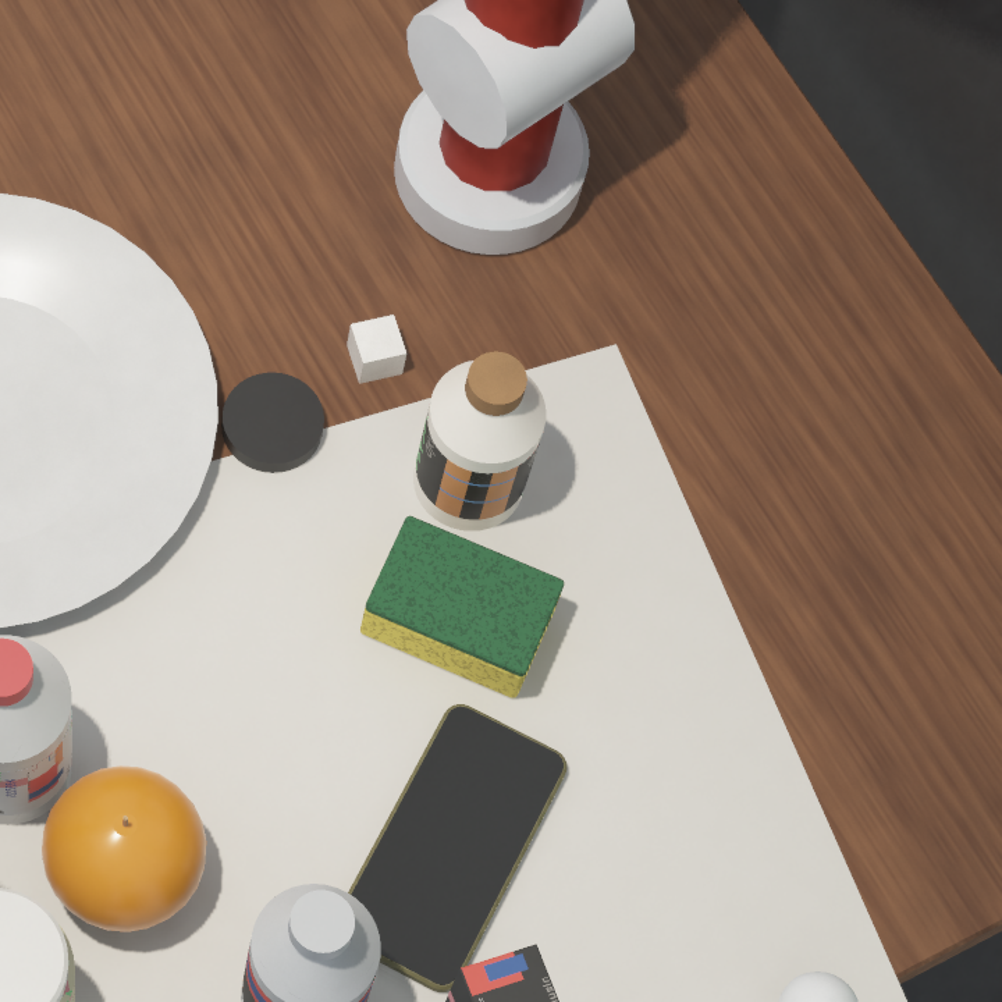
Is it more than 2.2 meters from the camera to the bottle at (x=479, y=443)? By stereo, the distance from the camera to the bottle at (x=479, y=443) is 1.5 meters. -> No.
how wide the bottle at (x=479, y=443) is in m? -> 0.06
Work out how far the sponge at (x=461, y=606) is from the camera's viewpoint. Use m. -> 1.52
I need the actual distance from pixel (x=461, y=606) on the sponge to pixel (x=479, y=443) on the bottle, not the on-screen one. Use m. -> 0.09
